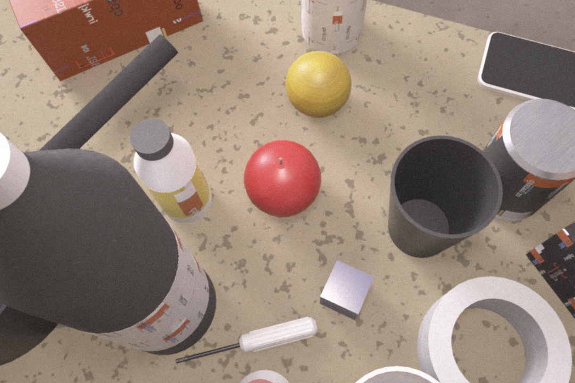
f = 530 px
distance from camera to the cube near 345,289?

17.9 inches

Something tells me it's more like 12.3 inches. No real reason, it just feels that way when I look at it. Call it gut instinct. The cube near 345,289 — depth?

17.9 inches

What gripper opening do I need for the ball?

2.5 inches

